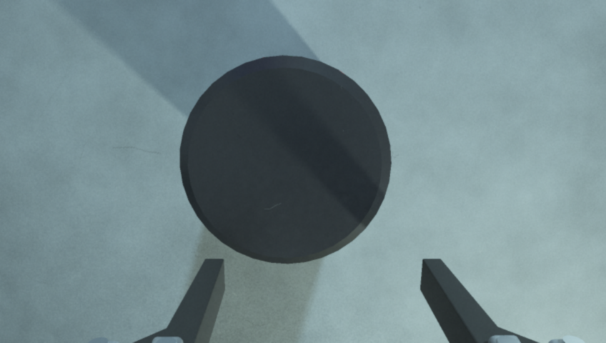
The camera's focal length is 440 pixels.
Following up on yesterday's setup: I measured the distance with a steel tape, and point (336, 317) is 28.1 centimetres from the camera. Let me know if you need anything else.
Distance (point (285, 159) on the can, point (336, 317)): 16.8 centimetres
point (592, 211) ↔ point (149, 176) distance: 26.9 centimetres
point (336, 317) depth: 28.1 centimetres
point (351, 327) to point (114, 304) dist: 15.3 centimetres
